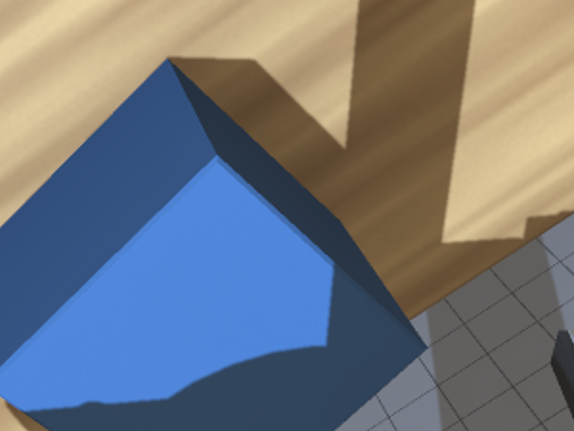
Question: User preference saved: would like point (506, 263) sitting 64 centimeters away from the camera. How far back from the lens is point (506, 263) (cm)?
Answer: 70.7 centimeters

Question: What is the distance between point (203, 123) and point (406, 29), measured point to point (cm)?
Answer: 4 centimeters

